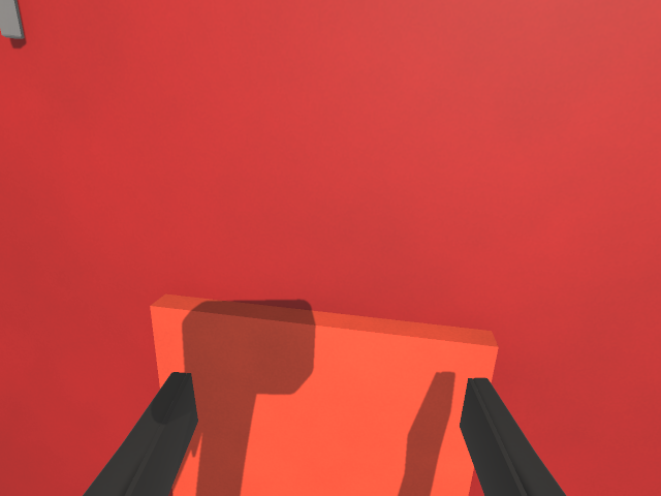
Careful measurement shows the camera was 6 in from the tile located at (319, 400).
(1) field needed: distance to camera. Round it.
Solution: 6 in
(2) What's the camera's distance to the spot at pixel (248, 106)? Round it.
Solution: 5 in
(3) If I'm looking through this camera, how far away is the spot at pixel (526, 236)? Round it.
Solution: 5 in
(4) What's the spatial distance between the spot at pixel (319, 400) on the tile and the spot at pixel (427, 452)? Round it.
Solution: 2 in
